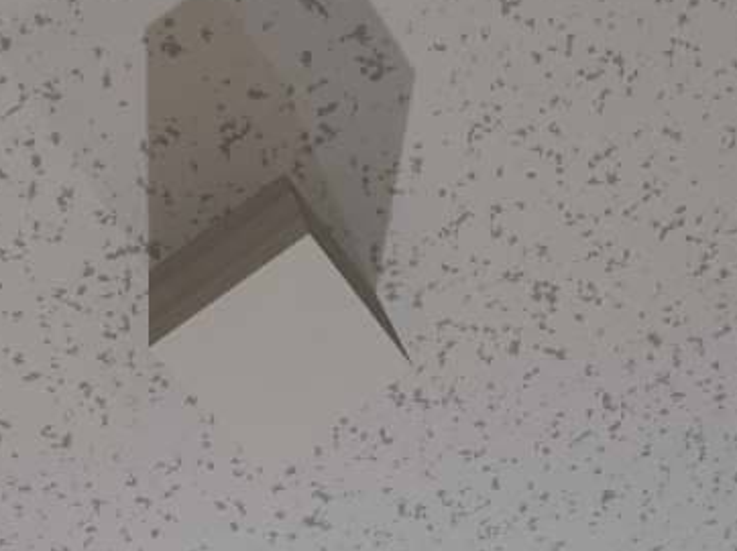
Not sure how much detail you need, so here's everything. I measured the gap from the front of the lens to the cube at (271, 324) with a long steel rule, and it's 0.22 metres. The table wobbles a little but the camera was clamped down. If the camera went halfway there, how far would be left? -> 0.11 metres
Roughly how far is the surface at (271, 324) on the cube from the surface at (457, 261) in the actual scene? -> 0.073 metres
